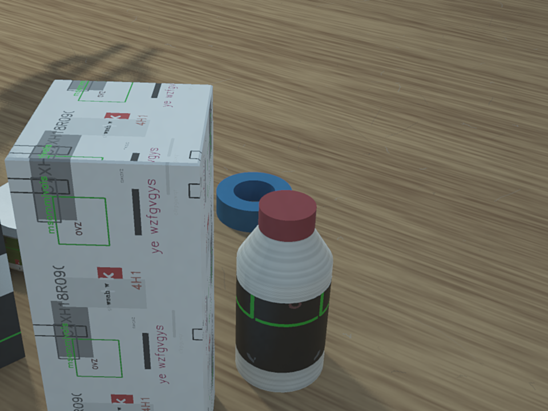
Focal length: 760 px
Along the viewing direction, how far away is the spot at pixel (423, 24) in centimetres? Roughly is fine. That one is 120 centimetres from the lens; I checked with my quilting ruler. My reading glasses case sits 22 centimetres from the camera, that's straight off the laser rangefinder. The camera sees the spot at pixel (423, 24) at a depth of 120 centimetres.
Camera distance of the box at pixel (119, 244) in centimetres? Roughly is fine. Measured from the camera, the box at pixel (119, 244) is 34 centimetres away.
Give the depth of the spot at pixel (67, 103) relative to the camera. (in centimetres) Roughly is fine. The spot at pixel (67, 103) is at a depth of 37 centimetres.
